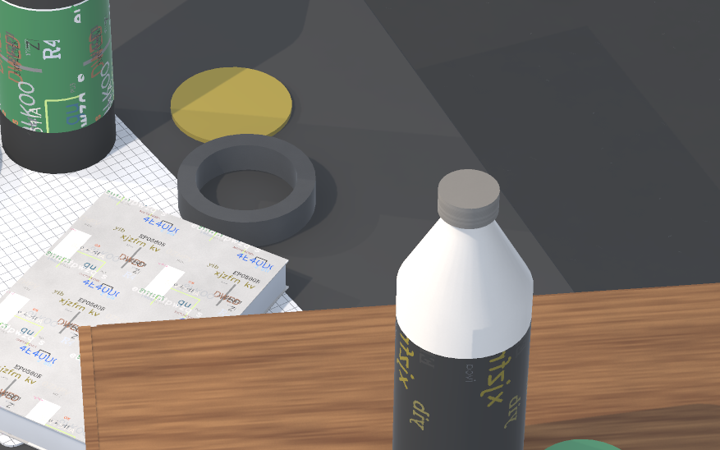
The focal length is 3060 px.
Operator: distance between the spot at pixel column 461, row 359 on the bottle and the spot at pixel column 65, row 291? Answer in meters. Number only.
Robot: 0.7
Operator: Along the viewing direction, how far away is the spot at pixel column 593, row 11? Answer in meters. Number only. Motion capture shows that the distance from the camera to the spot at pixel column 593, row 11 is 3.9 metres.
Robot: 3.9
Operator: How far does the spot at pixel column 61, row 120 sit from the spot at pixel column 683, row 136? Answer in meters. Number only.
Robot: 1.5
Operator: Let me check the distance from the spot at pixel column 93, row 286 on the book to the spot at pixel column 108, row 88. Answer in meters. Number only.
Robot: 0.2
